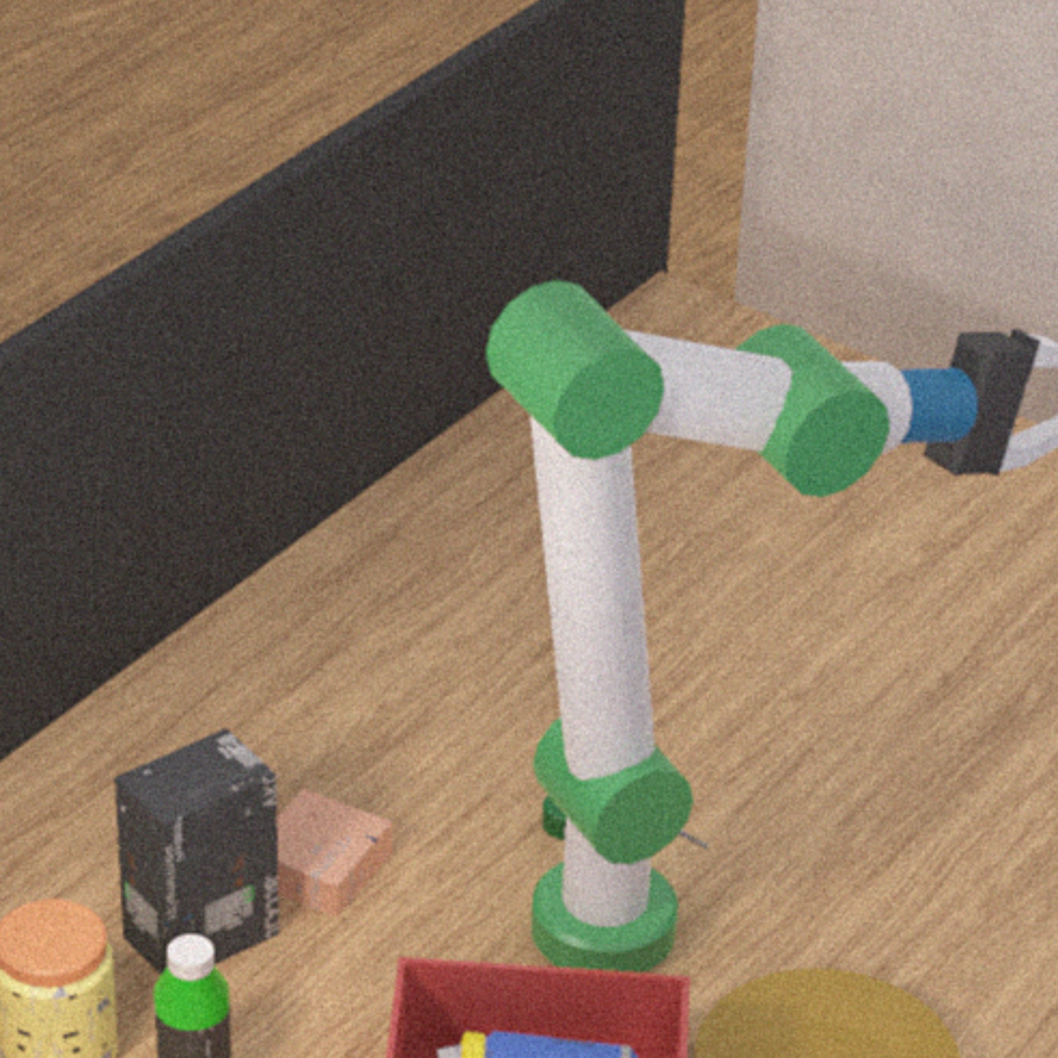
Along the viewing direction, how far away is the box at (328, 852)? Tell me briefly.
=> About 2.62 m.
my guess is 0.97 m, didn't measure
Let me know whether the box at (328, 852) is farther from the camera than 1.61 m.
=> Yep
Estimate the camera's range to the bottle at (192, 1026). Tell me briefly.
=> 2.42 m or so.
